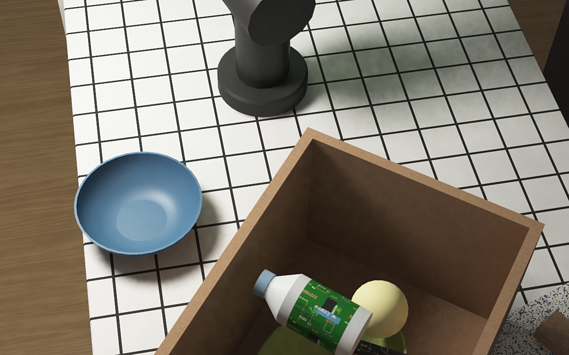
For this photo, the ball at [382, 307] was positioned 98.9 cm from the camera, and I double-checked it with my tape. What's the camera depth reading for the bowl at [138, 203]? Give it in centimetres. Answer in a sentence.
The depth of the bowl at [138, 203] is 124.2 centimetres.
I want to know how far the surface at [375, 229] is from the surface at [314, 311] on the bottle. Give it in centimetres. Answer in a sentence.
In the real scene, the surface at [314, 311] on the bottle and the surface at [375, 229] are separated by 20.8 centimetres, point to point.
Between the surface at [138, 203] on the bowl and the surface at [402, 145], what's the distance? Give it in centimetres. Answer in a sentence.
From the surface at [138, 203] on the bowl to the surface at [402, 145] it is 35.8 centimetres.
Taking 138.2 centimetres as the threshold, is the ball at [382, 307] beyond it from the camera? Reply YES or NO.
NO.
